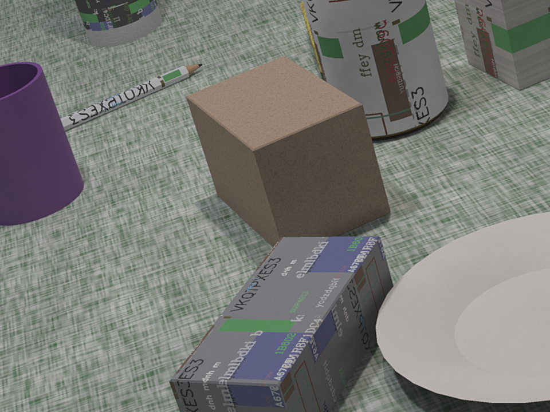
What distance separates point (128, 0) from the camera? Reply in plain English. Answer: Relative to the camera, point (128, 0) sits at a depth of 1.215 m.
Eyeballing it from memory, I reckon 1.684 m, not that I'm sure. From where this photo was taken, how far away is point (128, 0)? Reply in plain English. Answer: Along the camera's viewing axis, point (128, 0) is 1.215 m out.
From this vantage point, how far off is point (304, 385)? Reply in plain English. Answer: Point (304, 385) has a depth from the camera of 0.662 m.
